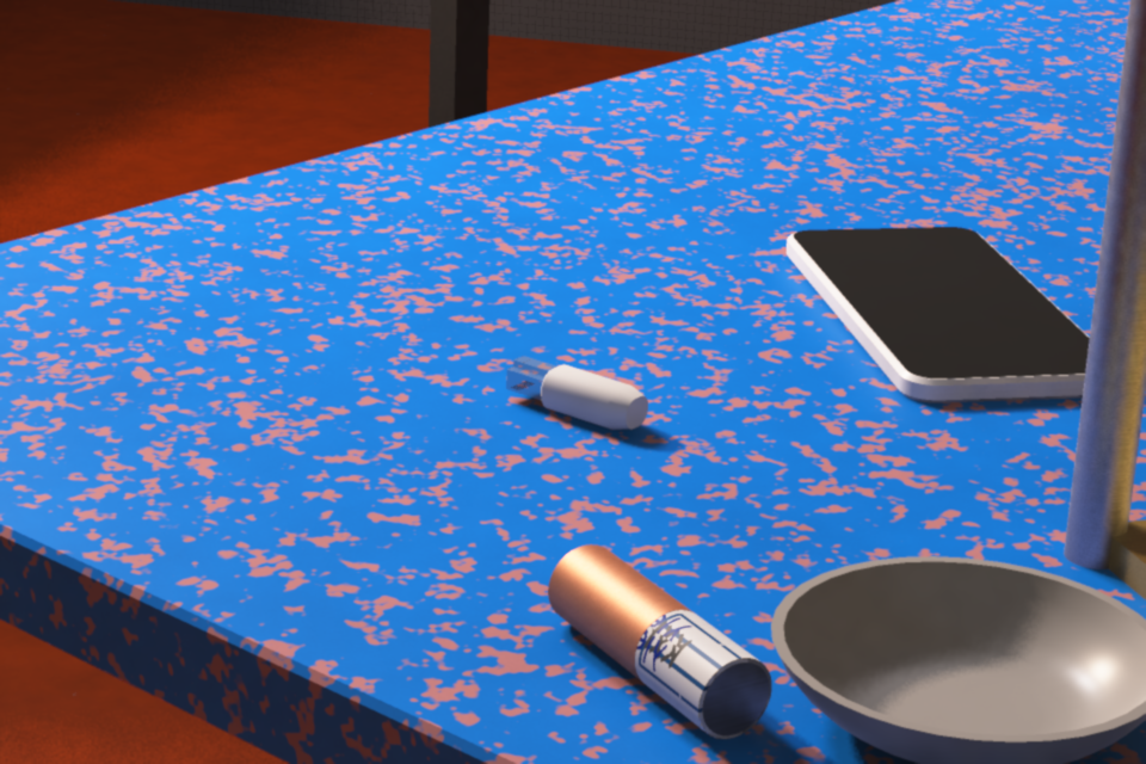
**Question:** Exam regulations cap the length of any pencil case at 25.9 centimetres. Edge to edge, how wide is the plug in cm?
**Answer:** 1.4 centimetres

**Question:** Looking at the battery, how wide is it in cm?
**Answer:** 2 centimetres

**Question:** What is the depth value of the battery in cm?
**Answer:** 61.1 centimetres

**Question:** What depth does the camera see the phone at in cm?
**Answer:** 86.5 centimetres

